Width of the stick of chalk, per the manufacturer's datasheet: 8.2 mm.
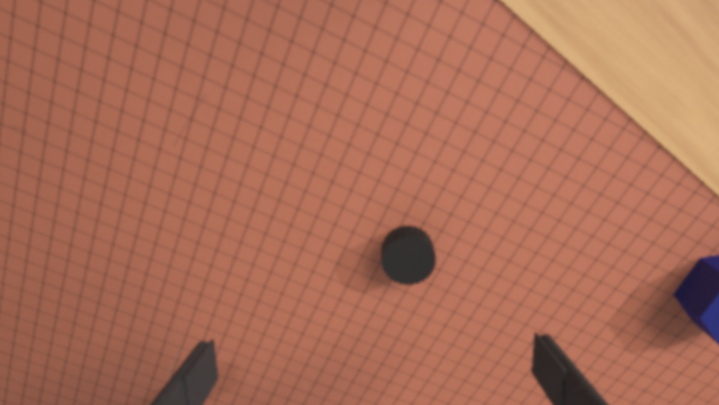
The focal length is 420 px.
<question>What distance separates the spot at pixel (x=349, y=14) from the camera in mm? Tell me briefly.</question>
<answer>172 millimeters from the camera.</answer>
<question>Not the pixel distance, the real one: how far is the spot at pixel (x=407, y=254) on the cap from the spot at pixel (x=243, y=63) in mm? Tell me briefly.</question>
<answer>I get 108 millimeters.</answer>
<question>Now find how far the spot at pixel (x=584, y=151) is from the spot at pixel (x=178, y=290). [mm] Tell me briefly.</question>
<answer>Just about 208 millimeters.</answer>
